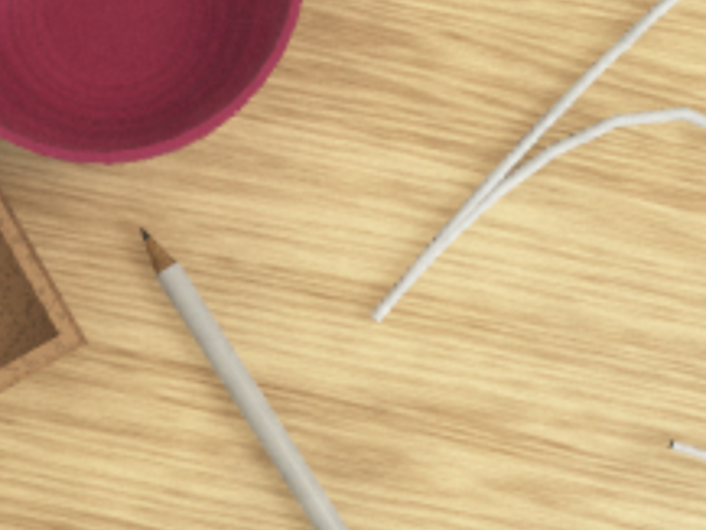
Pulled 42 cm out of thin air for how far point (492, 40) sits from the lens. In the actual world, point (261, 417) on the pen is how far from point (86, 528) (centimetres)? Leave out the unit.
6.7

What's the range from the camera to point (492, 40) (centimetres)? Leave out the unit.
39.3

